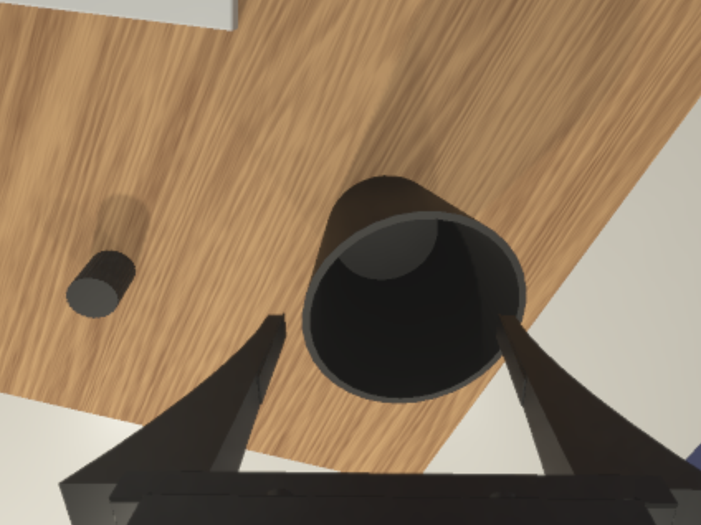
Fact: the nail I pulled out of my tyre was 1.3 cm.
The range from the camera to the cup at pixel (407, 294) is 25.7 cm.
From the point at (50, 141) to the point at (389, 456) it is 27.7 cm.
